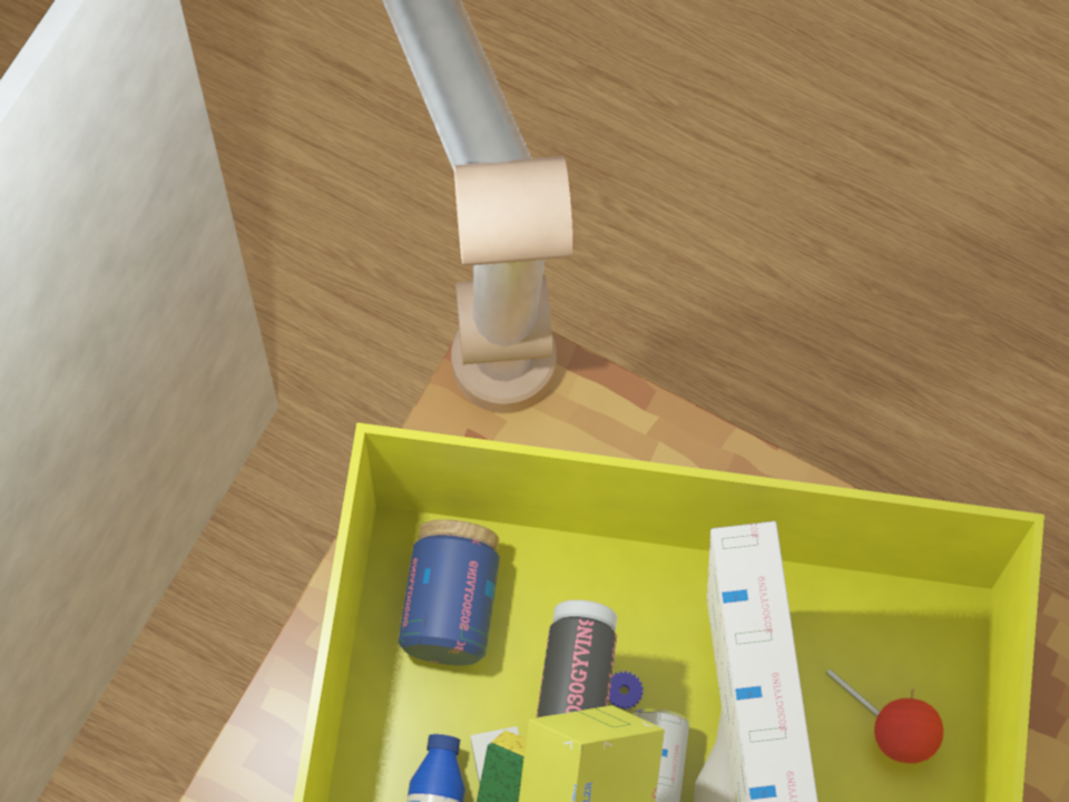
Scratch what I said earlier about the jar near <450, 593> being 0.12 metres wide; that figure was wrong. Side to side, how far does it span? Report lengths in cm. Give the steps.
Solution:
Distance ≈ 243.3 cm
Opposite edges: (407, 585), (493, 598)
Span in the image = √((493 - 407)² + (598 - 585)²) = 87 px
Focal length ≈ 2670 px
Actual span = distance × span in the image / focal length = 243.3 × 87 / 2670 = 7.9 cm
